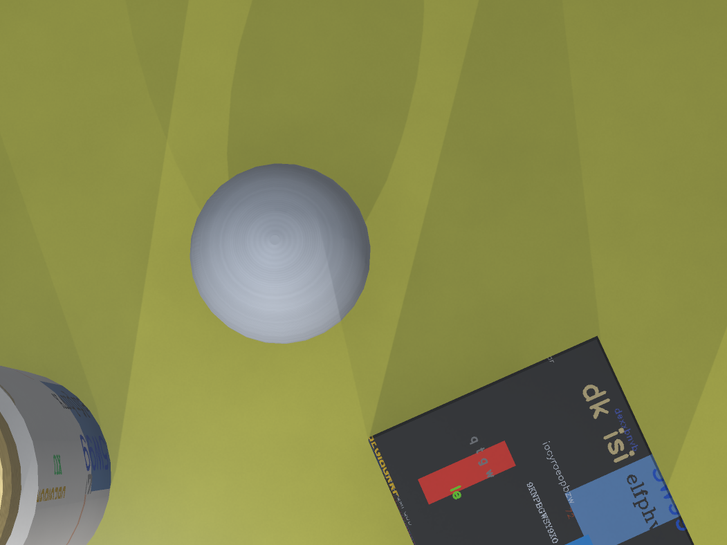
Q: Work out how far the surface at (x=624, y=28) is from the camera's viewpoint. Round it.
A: 56 cm
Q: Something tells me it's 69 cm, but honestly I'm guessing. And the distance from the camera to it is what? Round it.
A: 56 cm
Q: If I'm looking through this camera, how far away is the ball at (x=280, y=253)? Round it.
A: 48 cm
